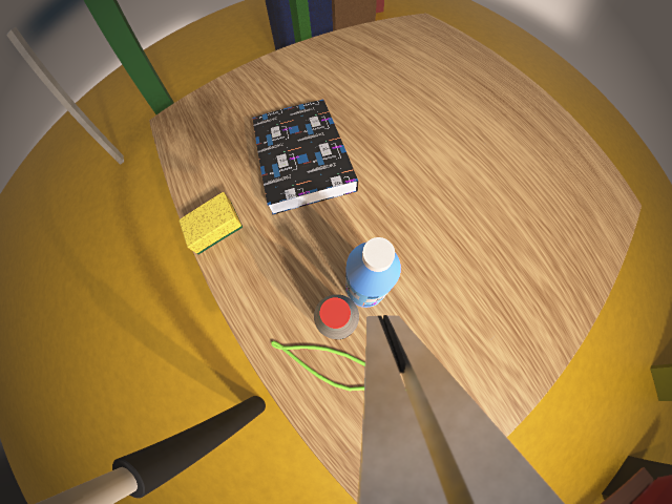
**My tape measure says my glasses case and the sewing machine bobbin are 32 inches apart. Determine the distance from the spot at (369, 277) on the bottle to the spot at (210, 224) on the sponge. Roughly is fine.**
11 inches

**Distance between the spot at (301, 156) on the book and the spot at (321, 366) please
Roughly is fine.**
13 inches

